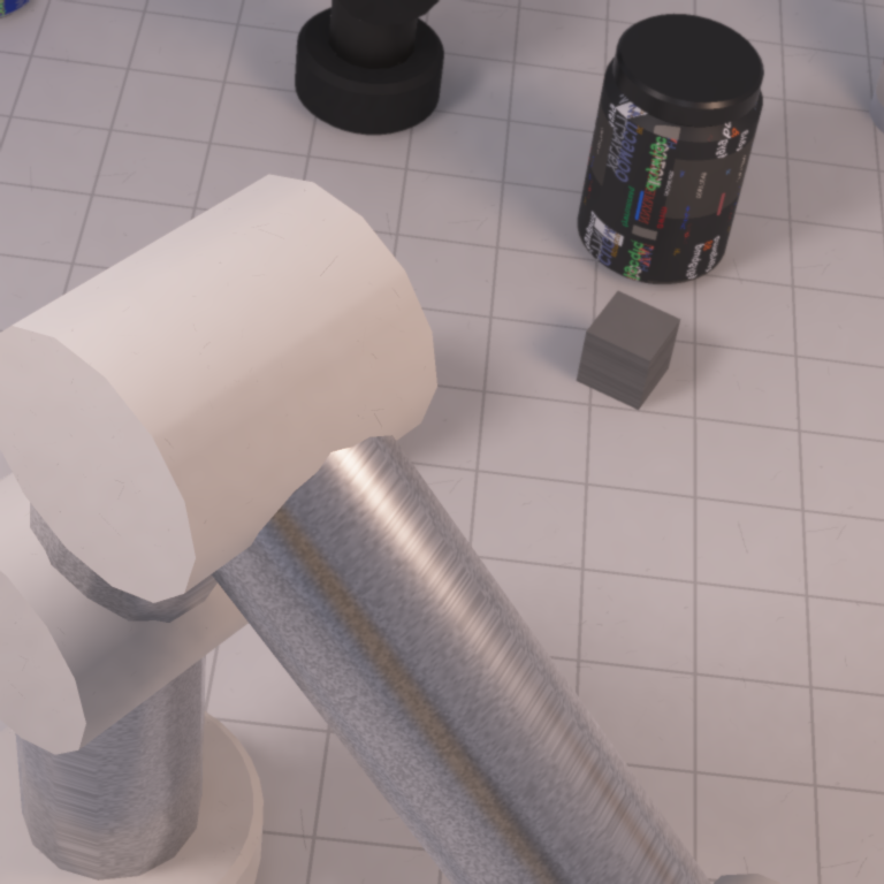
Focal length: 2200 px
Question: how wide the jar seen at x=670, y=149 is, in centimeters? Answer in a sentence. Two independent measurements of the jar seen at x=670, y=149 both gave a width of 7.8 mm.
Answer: Roughly 7.8 cm. The 7.8 mm figure must have the wrong number or unit.

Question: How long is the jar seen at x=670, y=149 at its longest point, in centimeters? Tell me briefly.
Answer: Approximately 13.6 cm.

